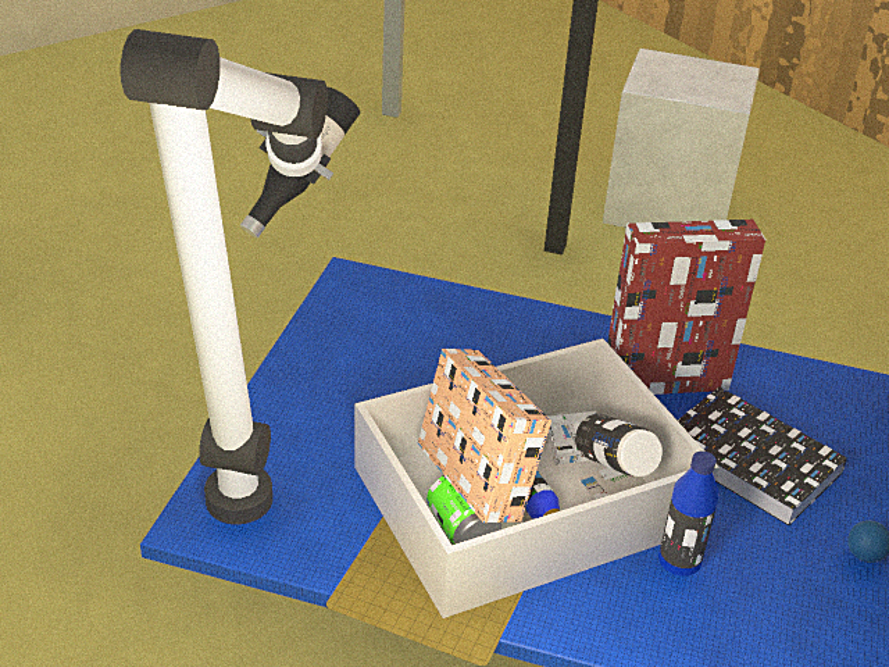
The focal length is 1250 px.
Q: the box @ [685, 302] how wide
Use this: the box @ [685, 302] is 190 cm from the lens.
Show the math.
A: Distance ~ 190.0 cm (given)
Opposite edges: (615, 292), (747, 314)
Span in pixels = sqrt((747 - 615)**2 + (314 - 292)**2) = 134 px
Real span = distance * span in pixels / focal length = 190.0 * 134 / 1250 = 20.4 cm
